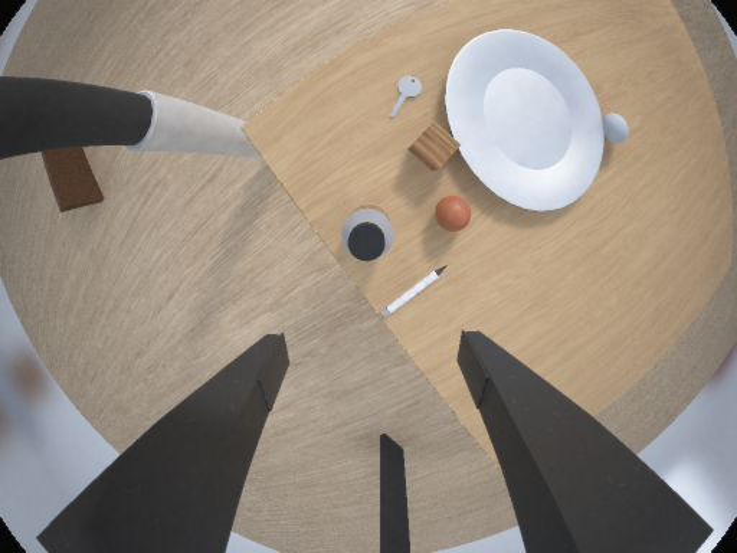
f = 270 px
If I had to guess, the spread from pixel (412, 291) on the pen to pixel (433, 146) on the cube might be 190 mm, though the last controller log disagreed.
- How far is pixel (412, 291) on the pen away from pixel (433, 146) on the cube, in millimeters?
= 168
